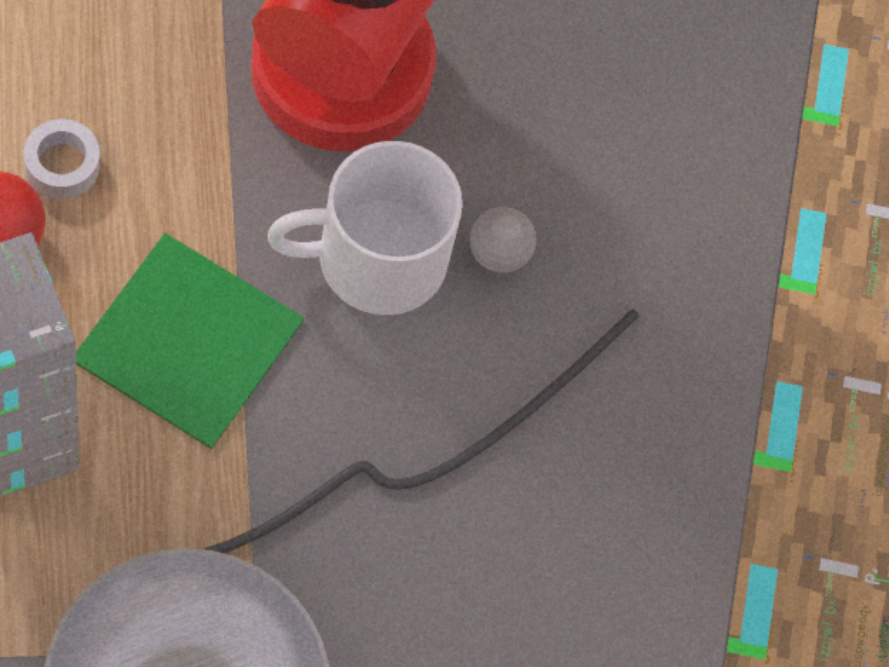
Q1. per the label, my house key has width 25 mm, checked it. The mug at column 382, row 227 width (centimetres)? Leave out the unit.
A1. 9

